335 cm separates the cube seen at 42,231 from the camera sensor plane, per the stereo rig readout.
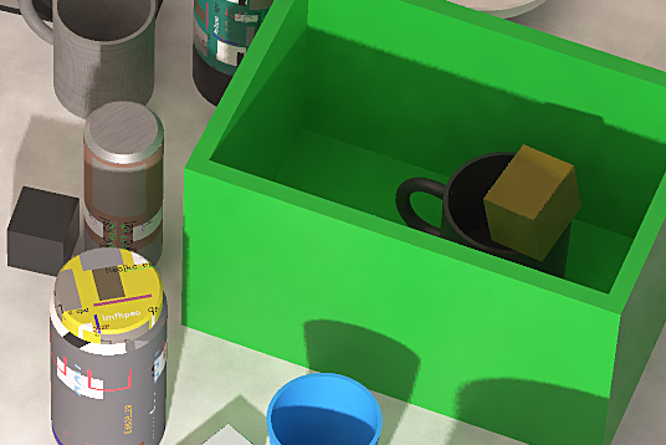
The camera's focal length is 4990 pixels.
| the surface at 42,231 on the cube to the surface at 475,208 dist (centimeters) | 29 |
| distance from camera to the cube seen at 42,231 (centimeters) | 335 |
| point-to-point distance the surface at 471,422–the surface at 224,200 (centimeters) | 23 |
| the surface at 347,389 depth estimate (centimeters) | 322 |
